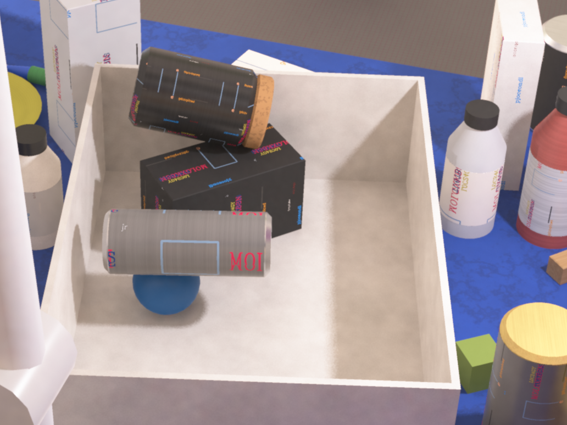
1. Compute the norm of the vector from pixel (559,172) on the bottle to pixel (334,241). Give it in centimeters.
That's roughly 21 cm.
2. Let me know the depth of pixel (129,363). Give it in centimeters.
Approximately 115.1 cm.
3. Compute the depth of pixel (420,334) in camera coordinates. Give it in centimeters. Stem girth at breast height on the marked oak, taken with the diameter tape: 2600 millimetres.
118.6 cm, roughly.
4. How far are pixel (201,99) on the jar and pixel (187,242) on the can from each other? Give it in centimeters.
Roughly 14.7 cm in a straight line.
